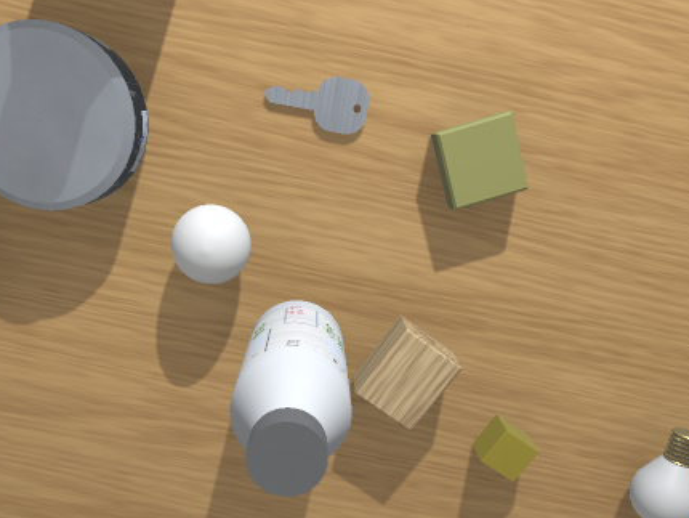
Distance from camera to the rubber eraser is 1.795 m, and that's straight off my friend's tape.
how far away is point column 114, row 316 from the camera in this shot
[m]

0.371 m.

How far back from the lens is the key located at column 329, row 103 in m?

0.354 m.

